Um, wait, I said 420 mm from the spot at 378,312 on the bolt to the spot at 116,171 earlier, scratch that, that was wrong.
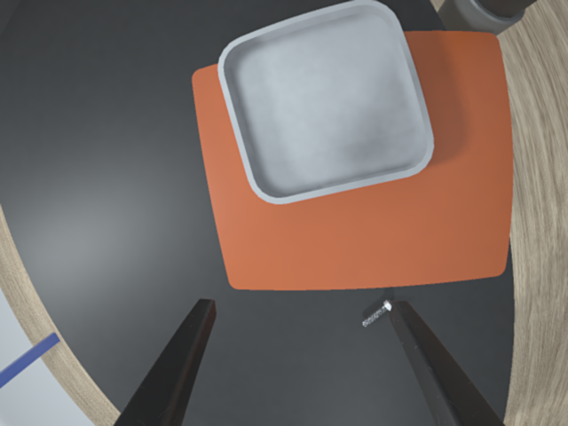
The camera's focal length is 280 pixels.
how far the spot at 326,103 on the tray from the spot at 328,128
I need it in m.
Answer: 0.029
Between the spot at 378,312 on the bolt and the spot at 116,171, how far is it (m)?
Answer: 0.455
